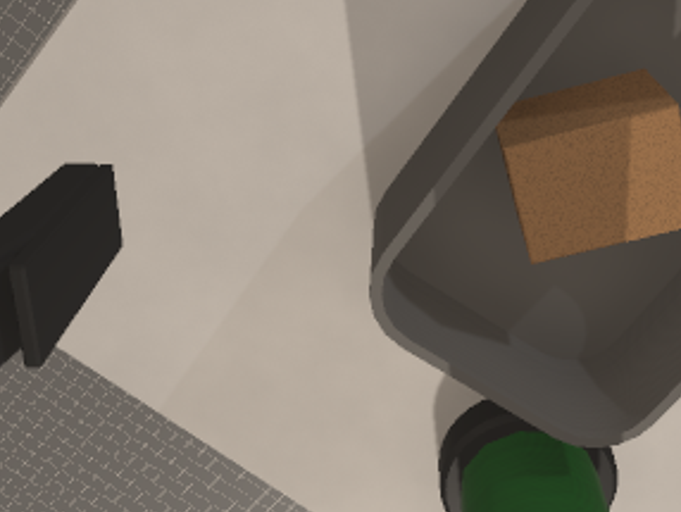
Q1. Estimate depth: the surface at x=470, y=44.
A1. 381 mm.

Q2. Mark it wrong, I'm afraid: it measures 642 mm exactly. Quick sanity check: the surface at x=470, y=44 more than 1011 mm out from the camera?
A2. Nope.

